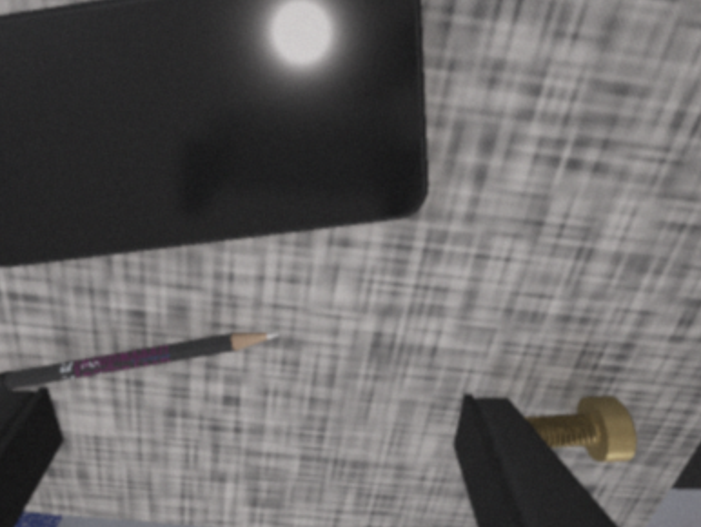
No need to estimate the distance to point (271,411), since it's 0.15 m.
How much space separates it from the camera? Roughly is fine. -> You said it's 0.15 m.
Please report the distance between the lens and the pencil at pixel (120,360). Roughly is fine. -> The depth is 0.13 m.
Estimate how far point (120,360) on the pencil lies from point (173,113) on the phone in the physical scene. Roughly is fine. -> 0.07 m
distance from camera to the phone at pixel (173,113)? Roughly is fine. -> The depth is 0.1 m.
